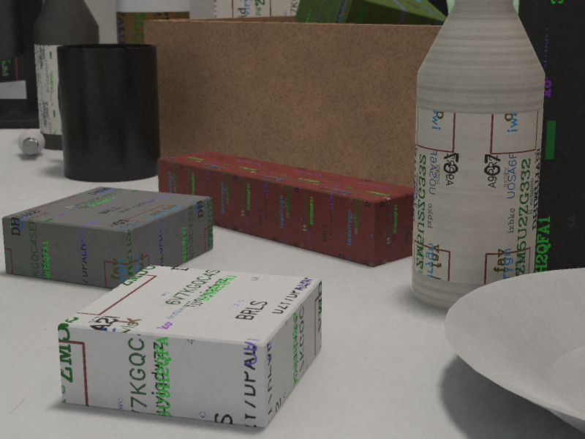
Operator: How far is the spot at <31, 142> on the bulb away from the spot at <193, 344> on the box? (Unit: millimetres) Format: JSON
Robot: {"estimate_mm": 558}
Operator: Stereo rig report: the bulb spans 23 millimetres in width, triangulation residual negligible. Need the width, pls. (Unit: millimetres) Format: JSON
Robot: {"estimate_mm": 23}
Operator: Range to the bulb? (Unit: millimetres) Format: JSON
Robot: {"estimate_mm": 841}
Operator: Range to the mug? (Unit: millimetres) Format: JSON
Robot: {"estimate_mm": 733}
